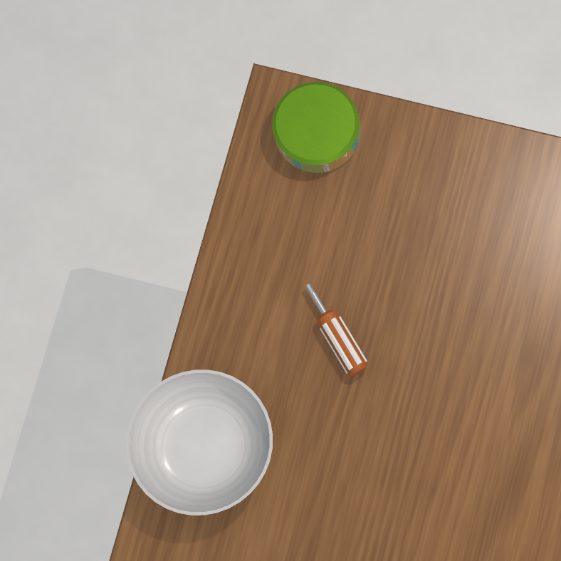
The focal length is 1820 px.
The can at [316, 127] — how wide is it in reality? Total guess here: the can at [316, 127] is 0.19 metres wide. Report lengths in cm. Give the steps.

Depth ≈ 176.6 cm
Opposite edges: (274, 138), (358, 117)
Size in pixels = √((358 − 274)² + (138 − 117)²) = 87 px
Real size = depth × size in pixels / focal length = 176.6 × 87 / 1820 = 8.4 cm
